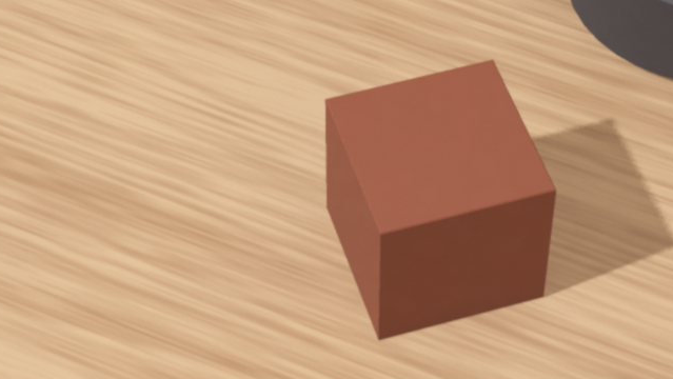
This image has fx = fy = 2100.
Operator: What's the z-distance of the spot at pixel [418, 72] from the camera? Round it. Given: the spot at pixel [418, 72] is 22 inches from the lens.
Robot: 22 inches.
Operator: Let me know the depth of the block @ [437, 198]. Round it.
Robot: ~19 inches.
